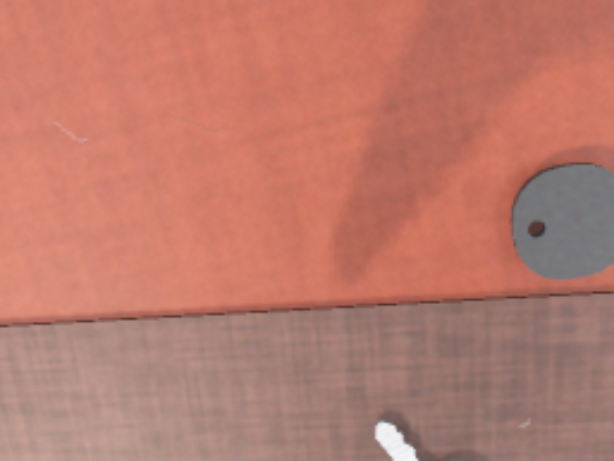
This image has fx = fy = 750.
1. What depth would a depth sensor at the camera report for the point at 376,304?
185 millimetres
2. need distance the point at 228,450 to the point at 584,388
93 millimetres
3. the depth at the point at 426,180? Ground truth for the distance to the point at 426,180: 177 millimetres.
177 millimetres
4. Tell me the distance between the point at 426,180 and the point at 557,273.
38 millimetres
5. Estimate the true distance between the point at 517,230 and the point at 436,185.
21 millimetres
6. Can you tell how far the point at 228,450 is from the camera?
195 millimetres
